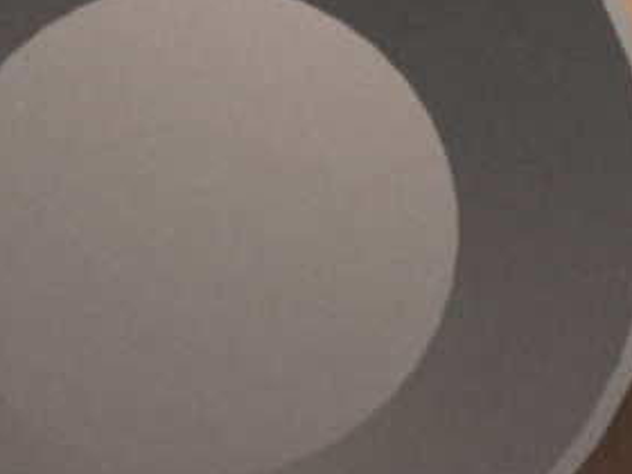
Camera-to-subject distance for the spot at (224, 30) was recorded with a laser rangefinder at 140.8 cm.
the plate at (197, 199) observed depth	139.6 cm
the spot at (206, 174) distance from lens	139.8 cm
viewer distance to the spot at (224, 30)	140.8 cm
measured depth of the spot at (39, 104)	140.2 cm
